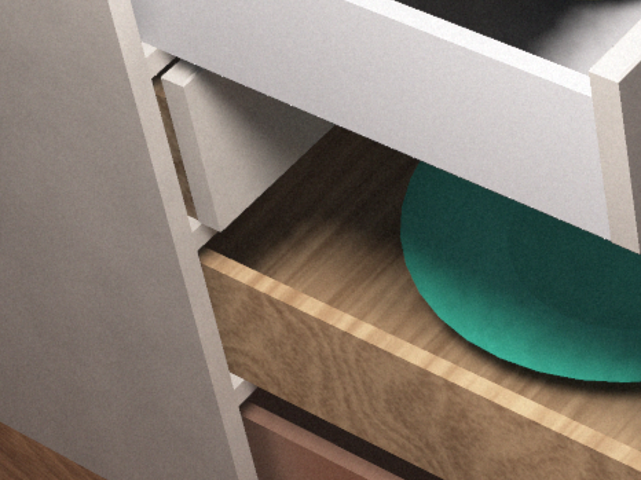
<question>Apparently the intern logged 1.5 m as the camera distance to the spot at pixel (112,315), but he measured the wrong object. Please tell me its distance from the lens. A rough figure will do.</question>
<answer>1.25 m.</answer>
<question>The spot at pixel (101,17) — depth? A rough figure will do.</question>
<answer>1.1 m.</answer>
